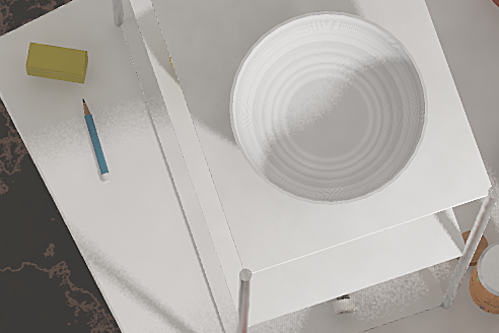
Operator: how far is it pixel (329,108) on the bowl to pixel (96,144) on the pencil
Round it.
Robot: Looks like 0.7 m.
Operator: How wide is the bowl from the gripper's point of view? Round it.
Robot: The bowl: about 0.2 m.
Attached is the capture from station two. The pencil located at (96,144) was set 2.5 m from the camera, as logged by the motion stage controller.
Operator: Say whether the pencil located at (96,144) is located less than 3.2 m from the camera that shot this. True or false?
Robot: True.
